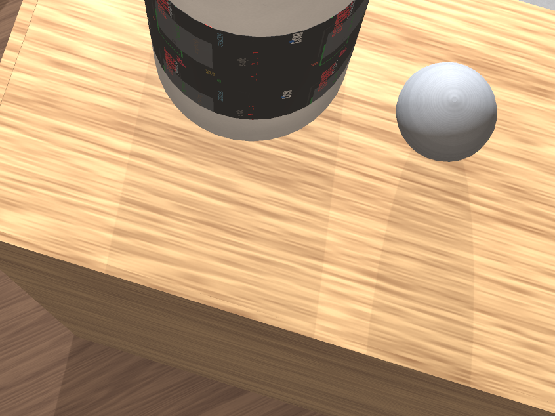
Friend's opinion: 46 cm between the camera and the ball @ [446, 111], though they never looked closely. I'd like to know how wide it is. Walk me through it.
Depth ≈ 58.6 cm
Opposite edges: (401, 89), (491, 134)
Apparent size = √((491 - 401)² + (134 - 89)²) = 101 px
Focal length ≈ 1390 px
Real size = depth × apparent size / focal length = 58.6 × 101 / 1390 = 4.3 cm
